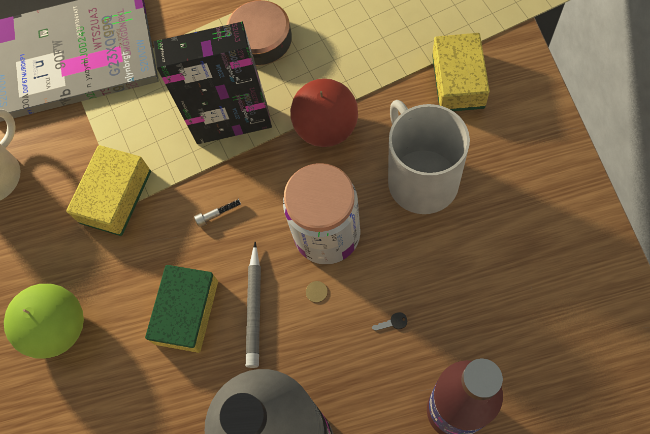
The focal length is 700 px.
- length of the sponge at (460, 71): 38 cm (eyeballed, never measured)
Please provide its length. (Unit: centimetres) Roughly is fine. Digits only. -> 10
